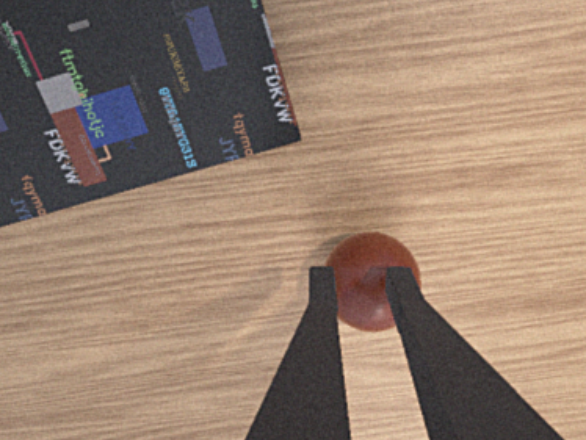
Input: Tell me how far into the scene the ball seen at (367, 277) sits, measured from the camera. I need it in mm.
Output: 176
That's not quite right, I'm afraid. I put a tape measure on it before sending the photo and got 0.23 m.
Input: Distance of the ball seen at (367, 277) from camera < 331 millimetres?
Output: yes
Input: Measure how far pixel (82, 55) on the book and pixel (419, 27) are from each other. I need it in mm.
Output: 174
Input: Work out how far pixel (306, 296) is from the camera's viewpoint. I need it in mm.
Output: 292
